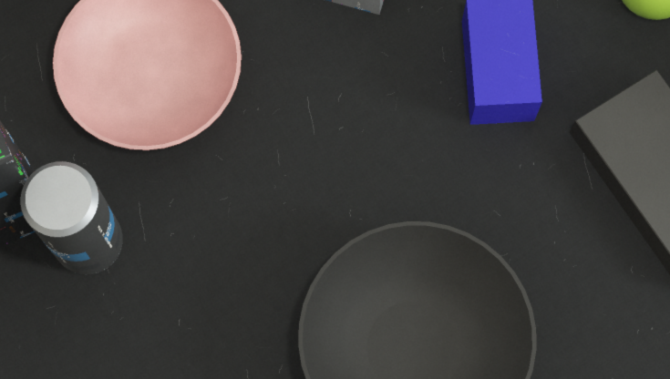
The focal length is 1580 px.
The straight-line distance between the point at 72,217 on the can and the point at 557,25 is 42 centimetres.
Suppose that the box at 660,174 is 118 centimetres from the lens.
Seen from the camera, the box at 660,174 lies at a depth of 118 centimetres.
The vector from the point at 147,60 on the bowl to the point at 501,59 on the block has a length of 28 centimetres.
